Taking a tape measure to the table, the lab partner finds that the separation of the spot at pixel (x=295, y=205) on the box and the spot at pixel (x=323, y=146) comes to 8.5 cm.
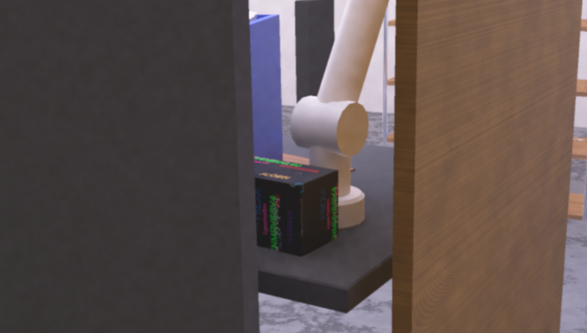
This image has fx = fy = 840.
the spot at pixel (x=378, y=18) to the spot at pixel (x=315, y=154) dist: 14.2 cm
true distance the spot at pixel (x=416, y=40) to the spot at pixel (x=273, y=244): 25.1 cm
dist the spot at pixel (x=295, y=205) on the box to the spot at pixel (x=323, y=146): 8.5 cm
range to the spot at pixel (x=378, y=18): 79.2 cm
